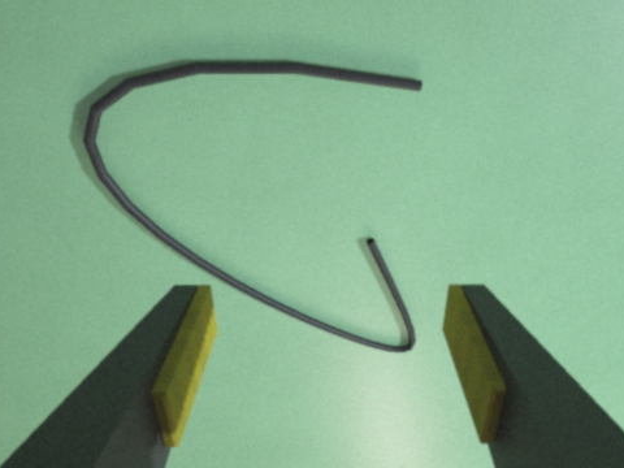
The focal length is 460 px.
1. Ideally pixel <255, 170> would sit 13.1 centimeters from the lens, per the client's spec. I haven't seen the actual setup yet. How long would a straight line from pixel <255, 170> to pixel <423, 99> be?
The distance is about 6.9 centimeters.
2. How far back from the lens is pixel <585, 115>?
Depth: 17.4 centimeters.
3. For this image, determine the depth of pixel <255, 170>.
Depth: 17.9 centimeters.
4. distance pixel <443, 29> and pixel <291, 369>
About 19.4 centimeters.
